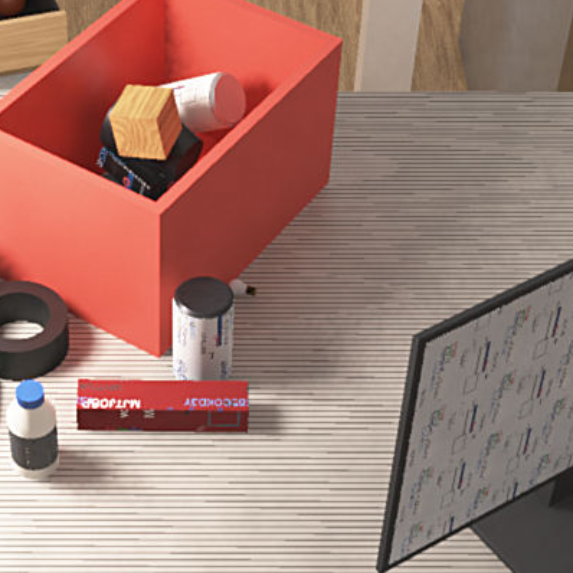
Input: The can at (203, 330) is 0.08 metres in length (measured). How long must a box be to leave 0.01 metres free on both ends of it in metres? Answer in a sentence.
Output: Going by the figure you gave, it's 0.1 metres.
